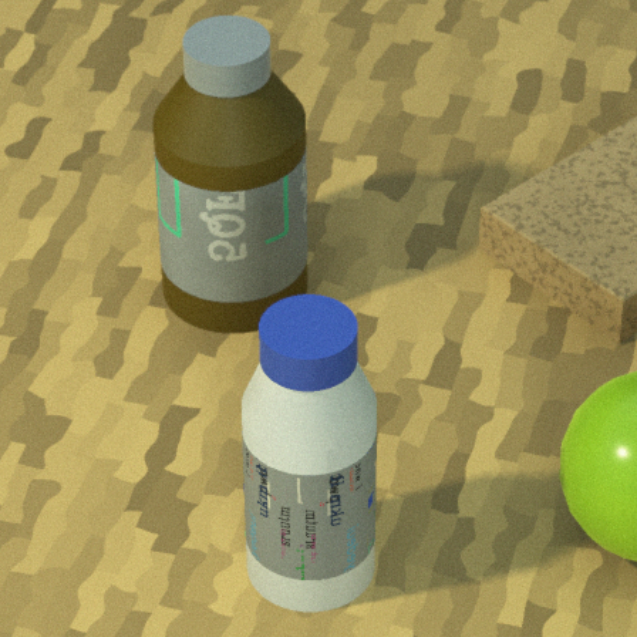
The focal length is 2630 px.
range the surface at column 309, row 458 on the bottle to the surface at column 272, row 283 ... 15 cm
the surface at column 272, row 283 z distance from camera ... 94.5 cm
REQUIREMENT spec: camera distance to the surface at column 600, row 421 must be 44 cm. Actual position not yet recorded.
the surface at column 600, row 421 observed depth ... 84.1 cm
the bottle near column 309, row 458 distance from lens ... 80.6 cm
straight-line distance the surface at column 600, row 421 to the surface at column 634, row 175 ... 17.2 cm
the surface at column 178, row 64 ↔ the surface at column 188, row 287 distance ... 16.3 cm
